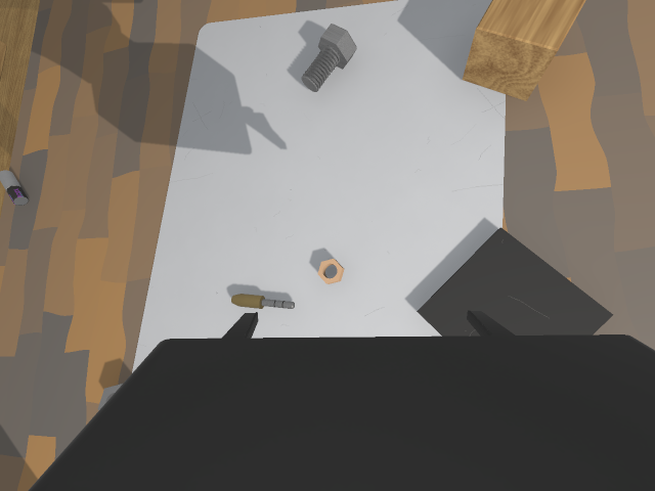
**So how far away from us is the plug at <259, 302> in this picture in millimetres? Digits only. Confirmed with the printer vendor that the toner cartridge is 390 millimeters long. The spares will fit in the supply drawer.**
273

